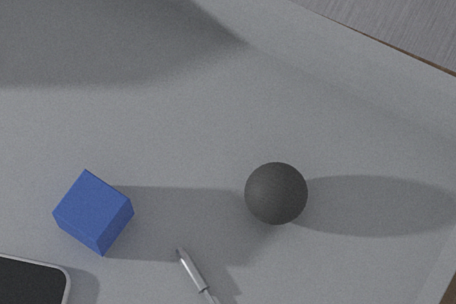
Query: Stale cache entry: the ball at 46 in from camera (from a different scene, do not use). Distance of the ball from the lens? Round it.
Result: around 36 in
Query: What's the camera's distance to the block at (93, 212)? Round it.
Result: around 36 in
